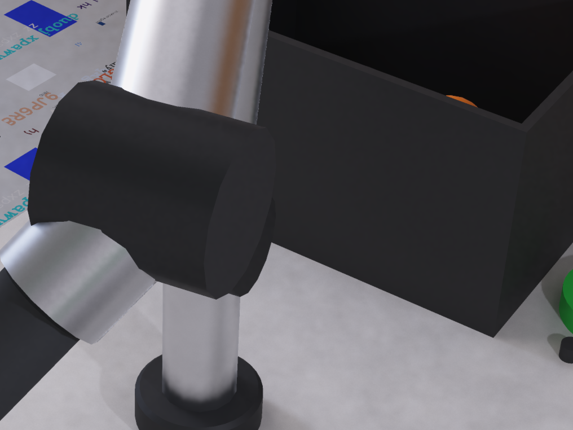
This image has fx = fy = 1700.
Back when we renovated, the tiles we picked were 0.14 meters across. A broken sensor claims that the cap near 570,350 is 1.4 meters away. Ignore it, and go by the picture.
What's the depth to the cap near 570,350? around 1.48 meters
